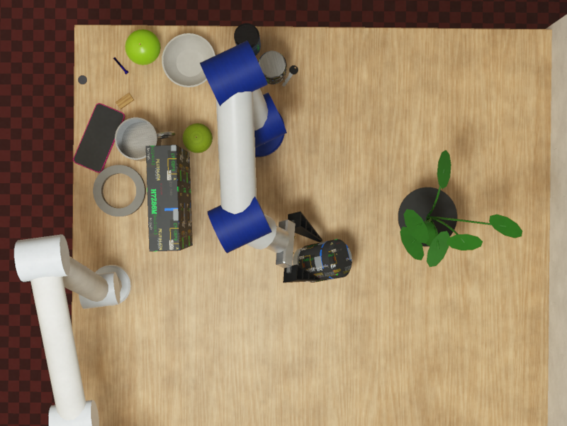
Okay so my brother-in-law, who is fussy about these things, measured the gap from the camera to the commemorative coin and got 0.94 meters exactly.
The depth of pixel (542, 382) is 2.22 meters.
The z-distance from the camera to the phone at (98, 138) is 2.21 meters.
